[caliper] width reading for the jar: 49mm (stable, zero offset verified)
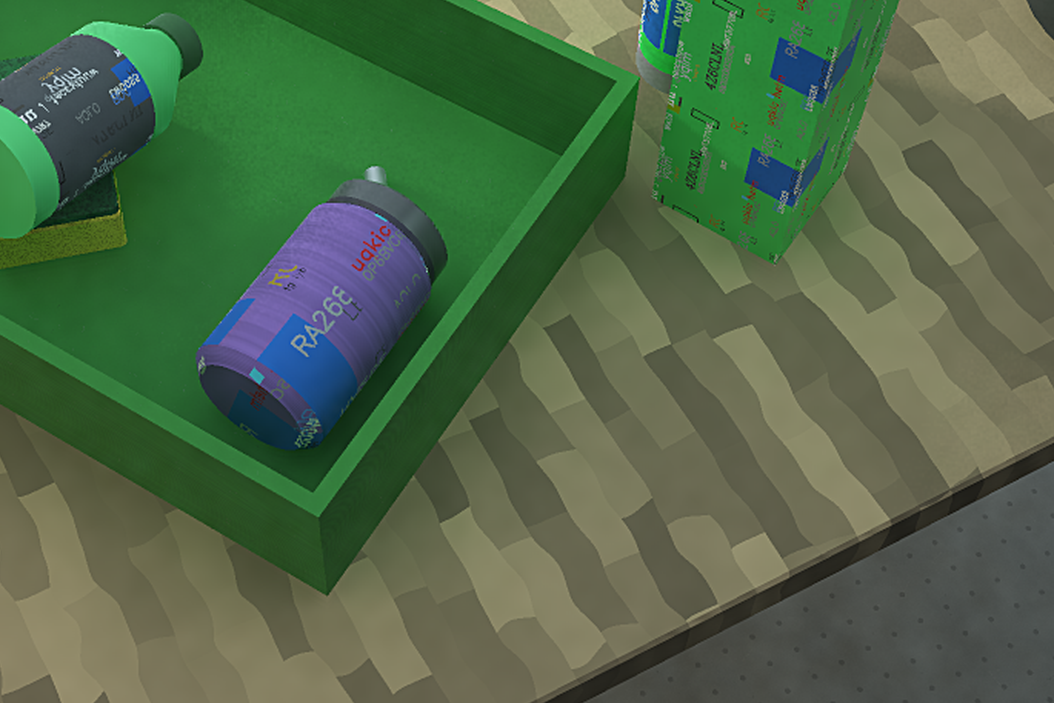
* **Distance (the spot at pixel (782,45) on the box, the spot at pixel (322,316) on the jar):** 169mm.
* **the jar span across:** 49mm.
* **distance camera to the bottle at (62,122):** 591mm.
